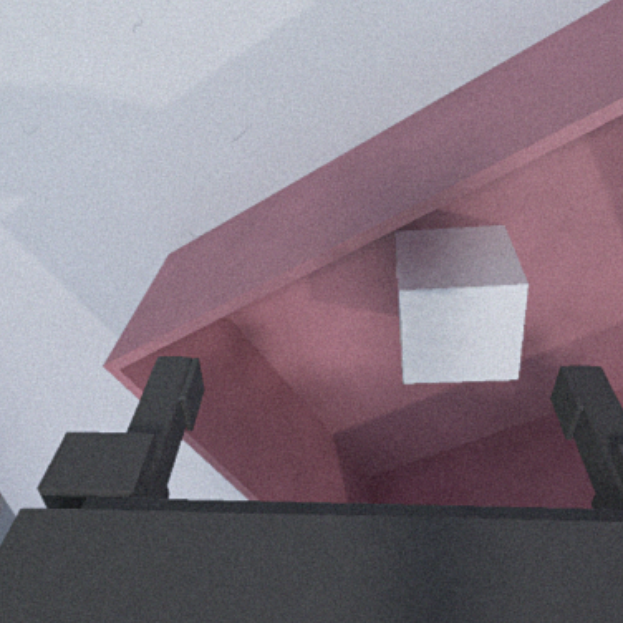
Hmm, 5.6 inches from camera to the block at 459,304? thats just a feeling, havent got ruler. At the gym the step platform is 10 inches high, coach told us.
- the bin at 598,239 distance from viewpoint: 9.1 inches.
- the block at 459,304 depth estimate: 7.9 inches.
